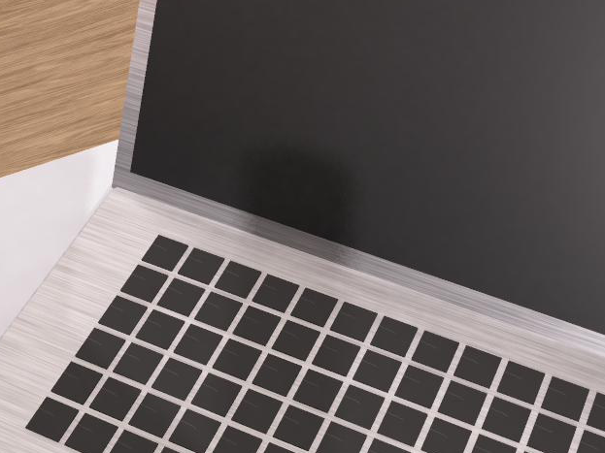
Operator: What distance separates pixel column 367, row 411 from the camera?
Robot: around 0.452 m
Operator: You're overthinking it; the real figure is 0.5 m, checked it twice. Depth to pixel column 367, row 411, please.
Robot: 0.5 m
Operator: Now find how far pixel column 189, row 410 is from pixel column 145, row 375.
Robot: around 0.029 m
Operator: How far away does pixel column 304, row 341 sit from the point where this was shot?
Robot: around 0.525 m
